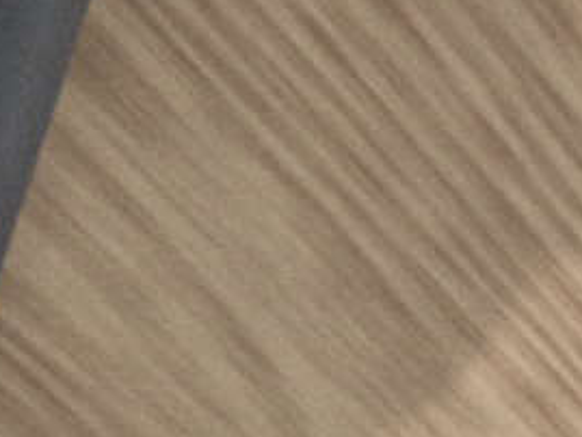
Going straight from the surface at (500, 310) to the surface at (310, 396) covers 2.7 centimeters.
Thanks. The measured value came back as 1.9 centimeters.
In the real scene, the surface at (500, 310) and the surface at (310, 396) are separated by 1.9 centimeters, point to point.
